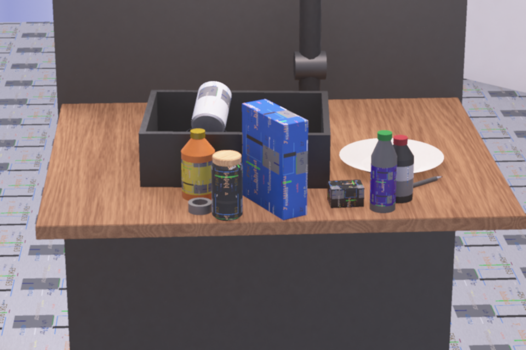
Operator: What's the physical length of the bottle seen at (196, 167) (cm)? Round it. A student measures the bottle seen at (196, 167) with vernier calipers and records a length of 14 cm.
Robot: 14 cm
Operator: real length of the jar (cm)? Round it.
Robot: 14 cm
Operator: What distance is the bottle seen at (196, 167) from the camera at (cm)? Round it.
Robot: 301 cm
